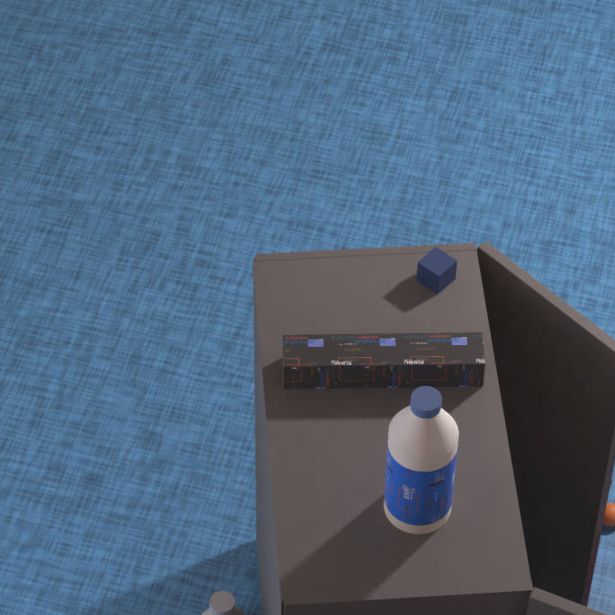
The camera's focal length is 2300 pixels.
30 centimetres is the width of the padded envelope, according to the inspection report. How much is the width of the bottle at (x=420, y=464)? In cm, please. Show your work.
Depth ≈ 225.7 cm
Edge pixels: (387, 457), (455, 462)
Span in pixels = √((455 − 387)² + (462 − 457)²) = 68 px
Physical span = depth × span in pixels ÷ focal length = 225.7 × 68 ÷ 2300 = 6.7 cm
